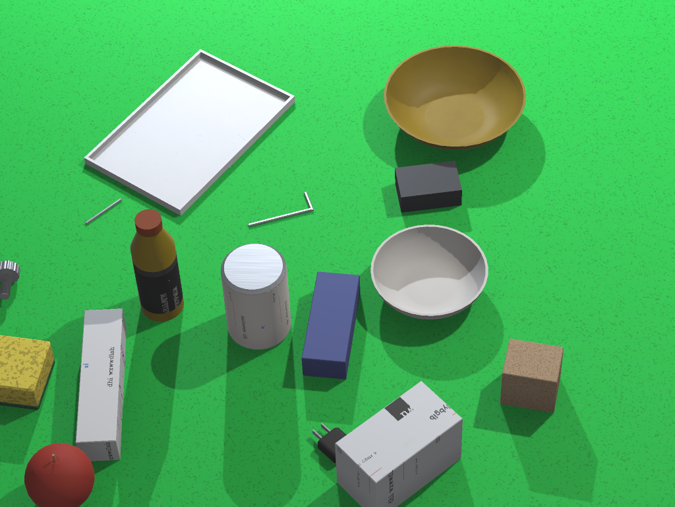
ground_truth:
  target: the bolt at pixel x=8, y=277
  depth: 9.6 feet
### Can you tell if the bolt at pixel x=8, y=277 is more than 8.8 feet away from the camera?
yes

